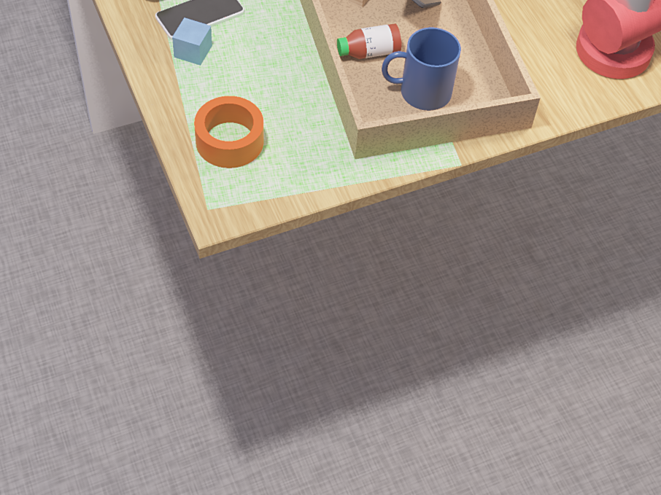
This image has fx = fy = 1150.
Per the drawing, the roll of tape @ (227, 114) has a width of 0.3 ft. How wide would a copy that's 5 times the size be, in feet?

1.5 ft

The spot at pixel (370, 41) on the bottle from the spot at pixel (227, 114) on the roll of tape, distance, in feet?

Around 0.8 ft

